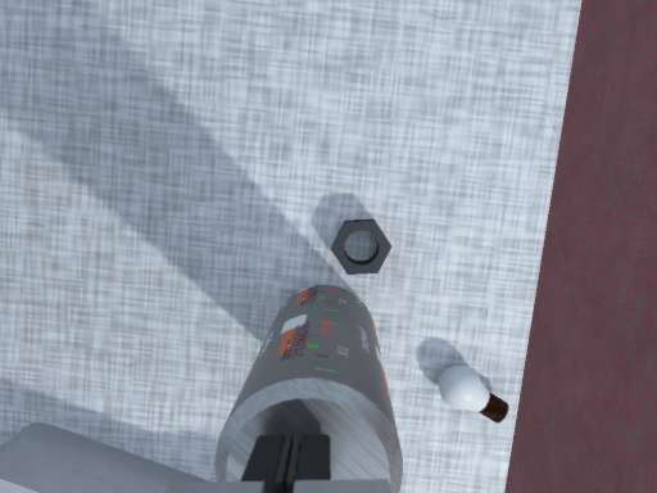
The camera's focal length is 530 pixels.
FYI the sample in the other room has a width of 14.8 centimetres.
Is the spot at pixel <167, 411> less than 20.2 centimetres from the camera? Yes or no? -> no
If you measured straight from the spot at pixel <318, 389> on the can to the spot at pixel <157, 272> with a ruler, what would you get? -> Around 16 centimetres, point to point.
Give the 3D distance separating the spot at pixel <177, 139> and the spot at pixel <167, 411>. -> Just about 14.4 centimetres.
